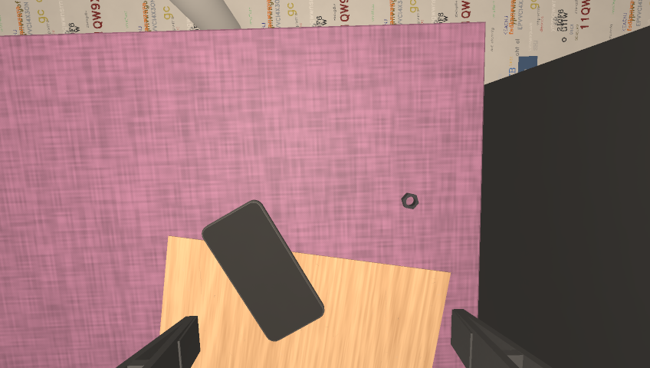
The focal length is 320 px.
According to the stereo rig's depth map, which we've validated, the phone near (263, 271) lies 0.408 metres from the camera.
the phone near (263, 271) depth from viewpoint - 0.408 metres
